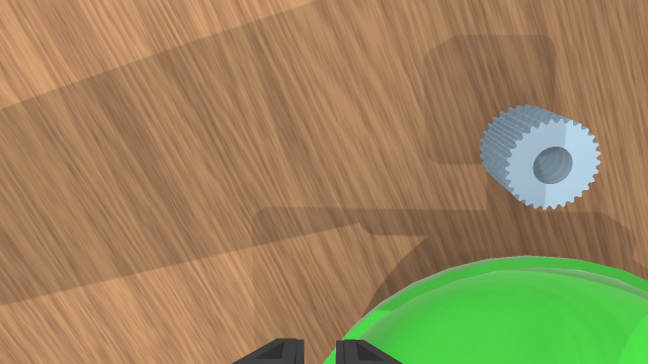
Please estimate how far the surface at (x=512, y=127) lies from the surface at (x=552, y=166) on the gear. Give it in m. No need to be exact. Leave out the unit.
0.02
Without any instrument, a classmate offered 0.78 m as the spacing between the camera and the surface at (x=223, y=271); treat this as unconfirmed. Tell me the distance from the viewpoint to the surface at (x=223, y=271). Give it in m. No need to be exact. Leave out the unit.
0.17
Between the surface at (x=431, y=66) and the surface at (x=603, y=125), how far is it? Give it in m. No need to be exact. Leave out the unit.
0.06
